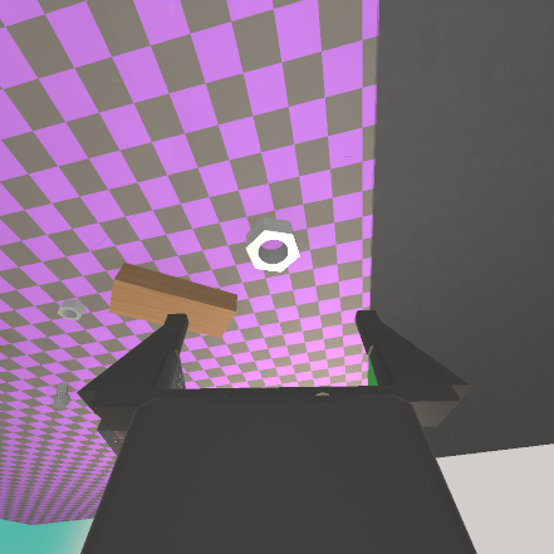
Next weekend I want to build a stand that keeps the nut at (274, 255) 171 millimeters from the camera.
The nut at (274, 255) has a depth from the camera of 226 millimeters.
